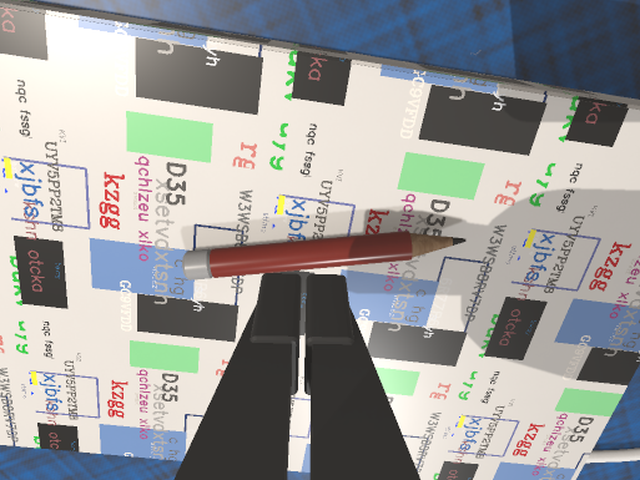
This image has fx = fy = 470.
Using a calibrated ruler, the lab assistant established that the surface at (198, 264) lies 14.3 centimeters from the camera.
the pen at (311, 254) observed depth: 14.2 centimeters
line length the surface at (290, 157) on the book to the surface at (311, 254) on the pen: 3 centimeters
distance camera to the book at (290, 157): 13.8 centimeters
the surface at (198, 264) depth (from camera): 14.3 centimeters
